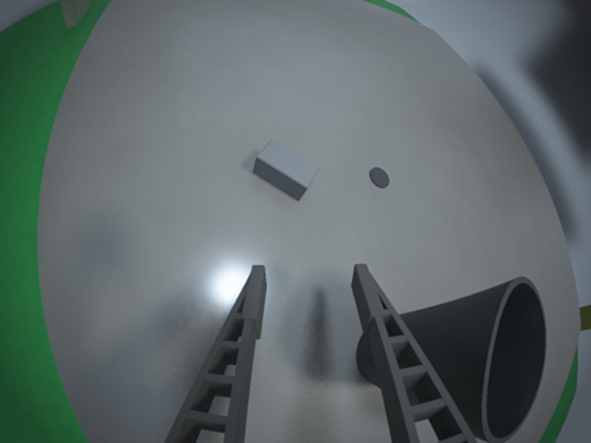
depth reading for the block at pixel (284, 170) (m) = 0.16
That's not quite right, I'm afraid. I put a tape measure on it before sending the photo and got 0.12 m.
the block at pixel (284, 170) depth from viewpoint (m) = 0.12
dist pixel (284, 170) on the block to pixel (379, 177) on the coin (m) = 0.07
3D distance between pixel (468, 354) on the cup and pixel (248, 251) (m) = 0.1
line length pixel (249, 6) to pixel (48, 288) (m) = 0.34
